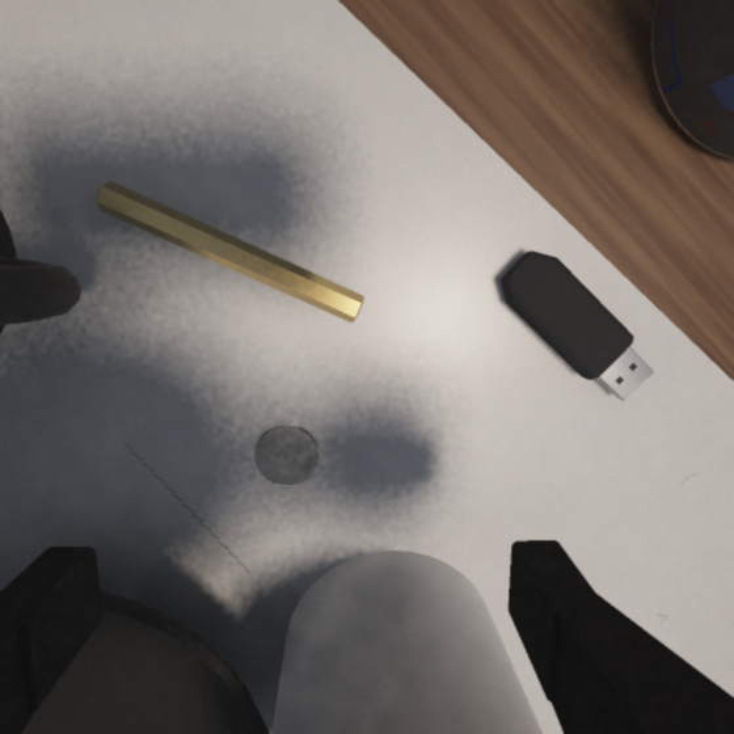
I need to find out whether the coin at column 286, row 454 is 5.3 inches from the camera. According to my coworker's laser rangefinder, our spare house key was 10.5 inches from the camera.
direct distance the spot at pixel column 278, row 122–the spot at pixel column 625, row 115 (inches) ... 3.7
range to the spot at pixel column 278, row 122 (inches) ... 5.4
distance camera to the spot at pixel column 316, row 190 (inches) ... 5.6
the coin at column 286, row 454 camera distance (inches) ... 6
